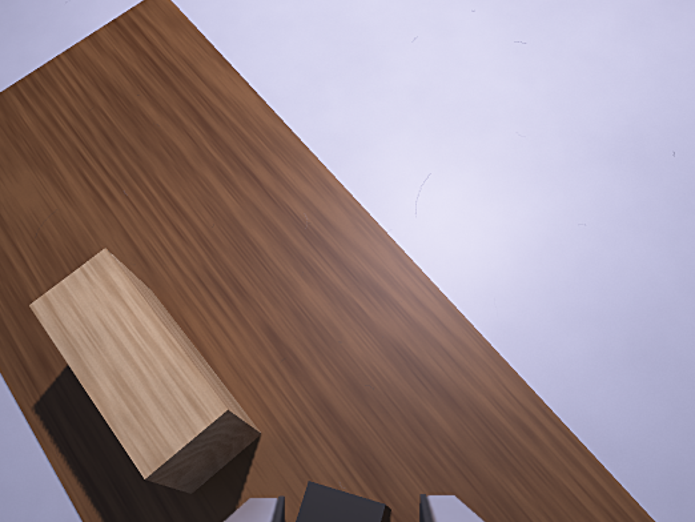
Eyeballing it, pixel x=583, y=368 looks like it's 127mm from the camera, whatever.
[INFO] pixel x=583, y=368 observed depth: 352mm
